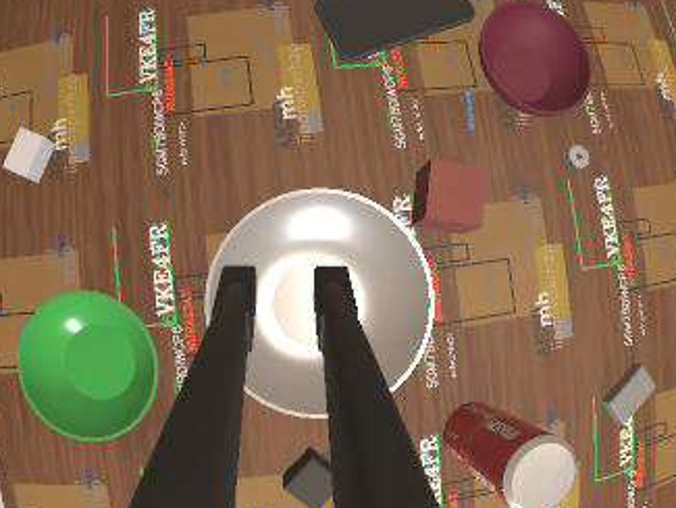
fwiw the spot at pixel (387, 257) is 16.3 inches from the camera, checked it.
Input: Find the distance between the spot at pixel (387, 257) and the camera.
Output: That's 16.3 inches.
